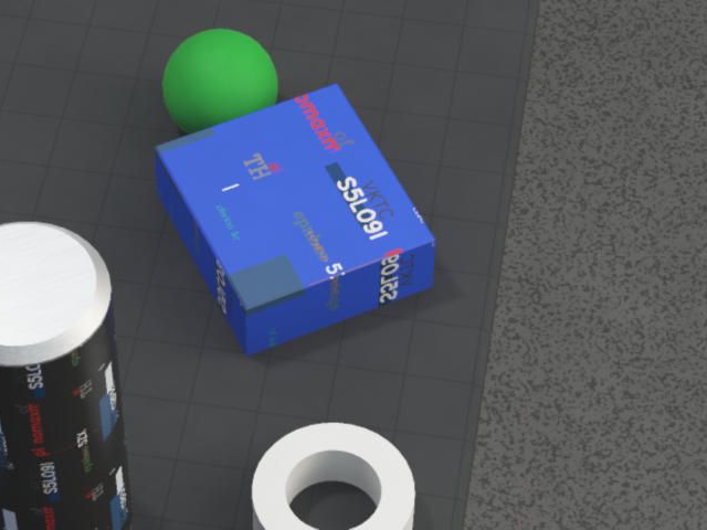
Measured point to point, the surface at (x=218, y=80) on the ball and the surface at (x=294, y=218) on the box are 6 centimetres apart.
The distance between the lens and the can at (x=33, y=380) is 74 centimetres.
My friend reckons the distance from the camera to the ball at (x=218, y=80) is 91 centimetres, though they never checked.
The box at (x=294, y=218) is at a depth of 90 centimetres.
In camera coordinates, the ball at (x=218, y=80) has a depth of 92 centimetres.
